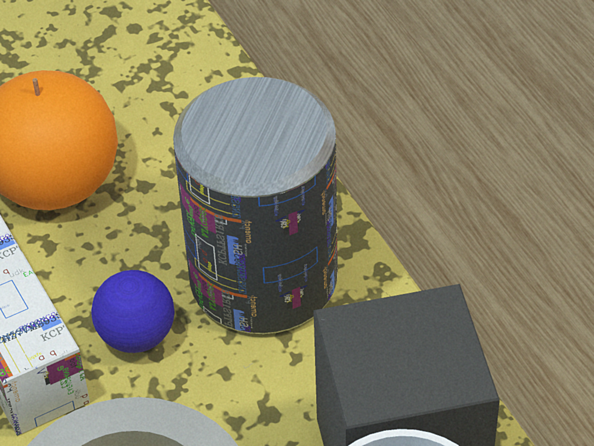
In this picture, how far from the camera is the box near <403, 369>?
730 millimeters
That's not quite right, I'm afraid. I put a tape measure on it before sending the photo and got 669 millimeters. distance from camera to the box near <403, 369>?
669 millimeters
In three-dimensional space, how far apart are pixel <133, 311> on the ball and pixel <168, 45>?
200 millimeters
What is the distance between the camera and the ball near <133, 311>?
748 millimeters
